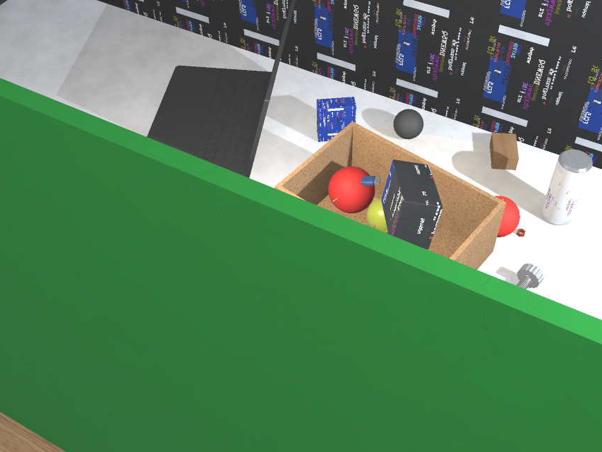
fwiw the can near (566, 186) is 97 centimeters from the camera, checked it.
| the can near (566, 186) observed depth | 97 centimeters |
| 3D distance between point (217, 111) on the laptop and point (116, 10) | 38.1 centimeters |
